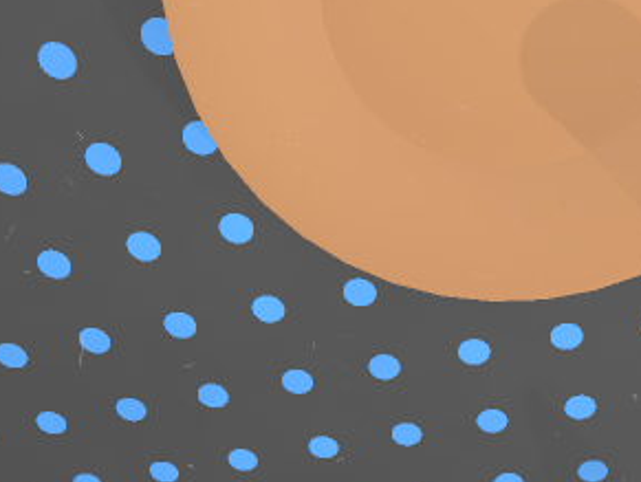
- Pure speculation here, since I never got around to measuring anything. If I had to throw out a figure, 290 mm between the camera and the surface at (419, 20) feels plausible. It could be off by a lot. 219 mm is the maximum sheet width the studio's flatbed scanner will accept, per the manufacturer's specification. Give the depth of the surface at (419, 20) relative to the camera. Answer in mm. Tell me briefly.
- The surface at (419, 20) has a depth from the camera of 284 mm.
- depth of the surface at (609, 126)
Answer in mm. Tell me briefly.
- The range from the camera to the surface at (609, 126) is 292 mm.
